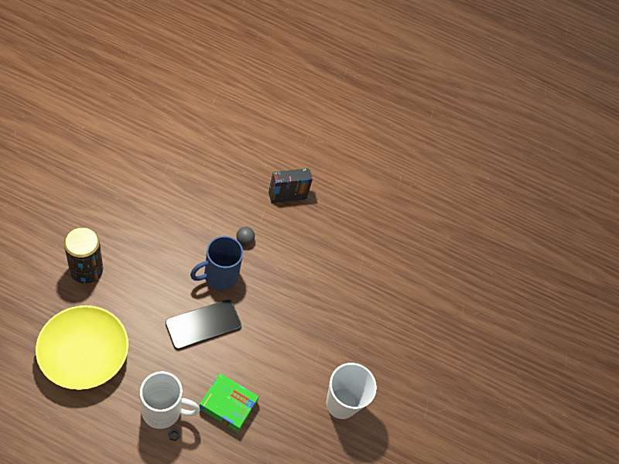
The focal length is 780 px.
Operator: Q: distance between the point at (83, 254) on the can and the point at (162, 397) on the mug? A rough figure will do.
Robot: About 1 ft.
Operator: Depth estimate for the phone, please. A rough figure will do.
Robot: About 5 ft.
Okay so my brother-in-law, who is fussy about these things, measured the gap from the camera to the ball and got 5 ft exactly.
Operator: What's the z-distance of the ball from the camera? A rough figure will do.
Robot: 5 ft.
